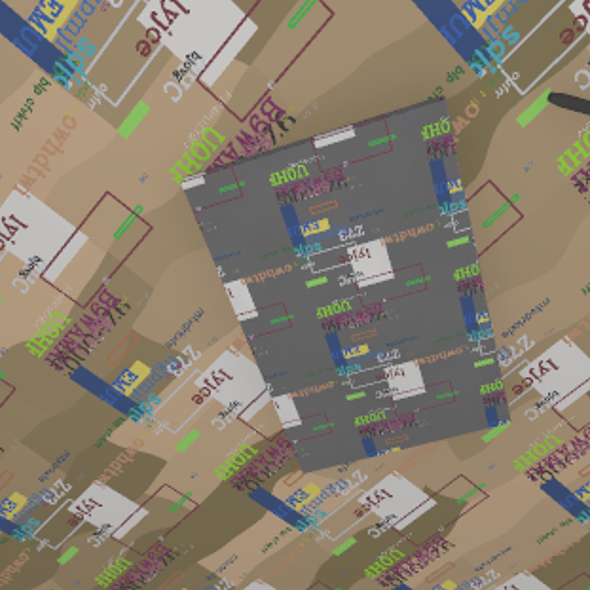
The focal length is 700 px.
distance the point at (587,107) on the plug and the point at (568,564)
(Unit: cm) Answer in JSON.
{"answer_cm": 35}
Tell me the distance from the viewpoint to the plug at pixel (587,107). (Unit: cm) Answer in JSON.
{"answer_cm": 36.7}
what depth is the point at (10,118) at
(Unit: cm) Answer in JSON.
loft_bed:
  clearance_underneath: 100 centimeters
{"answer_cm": 38.8}
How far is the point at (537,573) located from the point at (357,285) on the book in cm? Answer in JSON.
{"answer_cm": 29.8}
